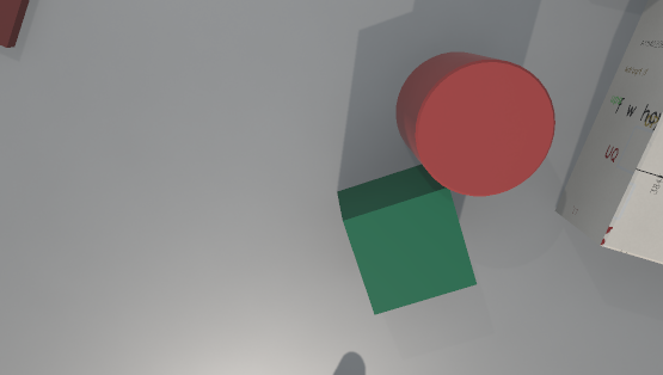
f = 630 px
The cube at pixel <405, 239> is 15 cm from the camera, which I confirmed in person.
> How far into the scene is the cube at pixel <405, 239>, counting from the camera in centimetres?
15 cm
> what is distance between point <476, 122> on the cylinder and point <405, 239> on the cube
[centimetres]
3 cm
